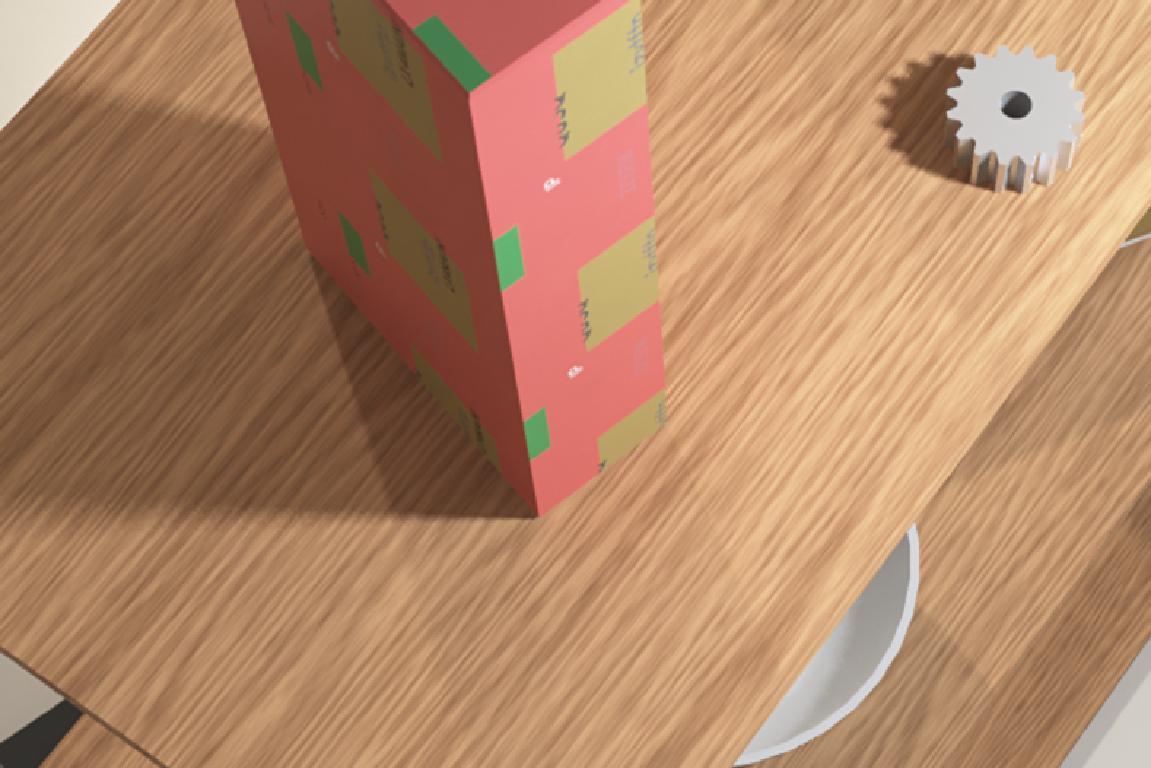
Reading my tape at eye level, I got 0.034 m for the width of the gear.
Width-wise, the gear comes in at 0.034 m.
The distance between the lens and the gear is 0.743 m.
